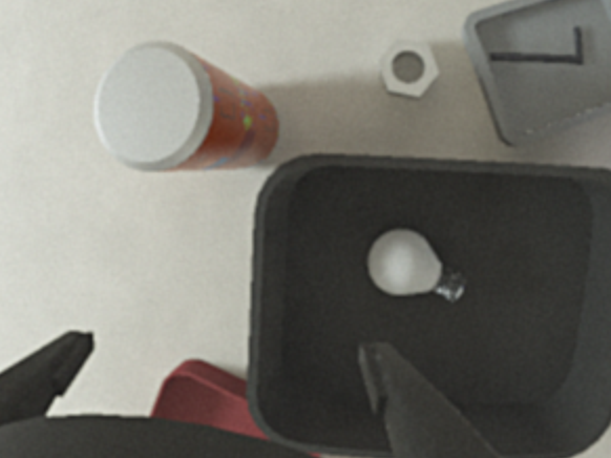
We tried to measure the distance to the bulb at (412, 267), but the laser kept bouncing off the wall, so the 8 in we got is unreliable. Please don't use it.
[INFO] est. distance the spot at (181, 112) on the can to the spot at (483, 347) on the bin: 9 in
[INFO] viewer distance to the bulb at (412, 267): 10 in
